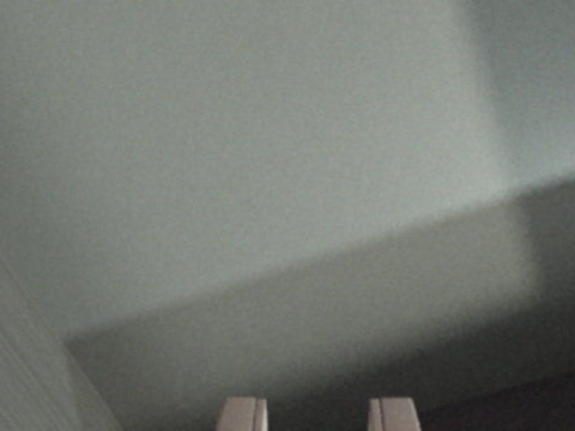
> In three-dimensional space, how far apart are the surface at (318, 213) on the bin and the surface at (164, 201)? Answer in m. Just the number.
0.054
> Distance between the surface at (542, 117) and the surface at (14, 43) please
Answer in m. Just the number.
0.169
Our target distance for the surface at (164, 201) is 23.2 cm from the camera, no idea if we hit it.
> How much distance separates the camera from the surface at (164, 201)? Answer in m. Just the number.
0.234
